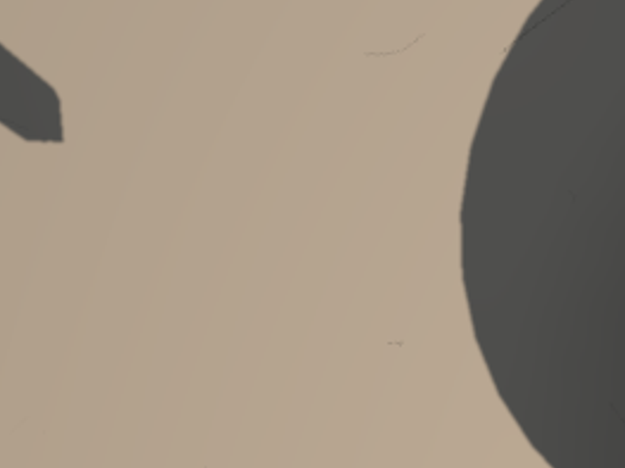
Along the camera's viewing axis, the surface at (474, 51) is 6.3 inches out.
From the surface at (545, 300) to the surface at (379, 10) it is 2.4 inches.
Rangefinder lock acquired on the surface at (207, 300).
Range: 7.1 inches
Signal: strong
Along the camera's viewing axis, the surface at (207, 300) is 7.1 inches out.
